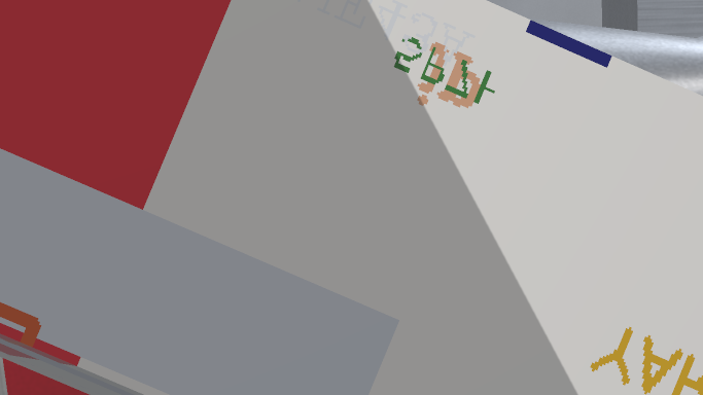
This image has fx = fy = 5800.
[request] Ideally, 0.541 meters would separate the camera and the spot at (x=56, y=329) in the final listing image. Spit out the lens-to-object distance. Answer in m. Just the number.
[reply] 0.736
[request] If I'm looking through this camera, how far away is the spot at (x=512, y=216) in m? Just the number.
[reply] 0.747
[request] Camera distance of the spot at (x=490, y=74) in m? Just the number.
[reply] 0.747
